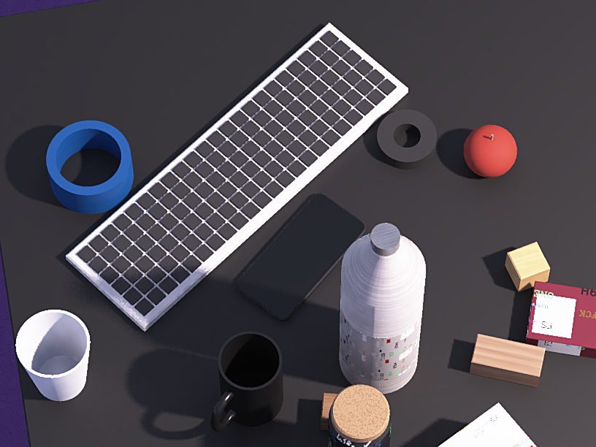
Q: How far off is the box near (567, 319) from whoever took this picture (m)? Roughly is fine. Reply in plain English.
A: The depth is 2.8 m.
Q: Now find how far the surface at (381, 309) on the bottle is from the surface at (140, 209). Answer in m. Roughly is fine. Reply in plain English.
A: roughly 0.4 m
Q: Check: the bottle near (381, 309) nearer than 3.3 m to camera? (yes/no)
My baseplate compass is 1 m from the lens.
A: Yes.
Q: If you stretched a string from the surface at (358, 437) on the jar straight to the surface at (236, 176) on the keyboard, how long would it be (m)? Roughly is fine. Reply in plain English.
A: 0.4 m or so.
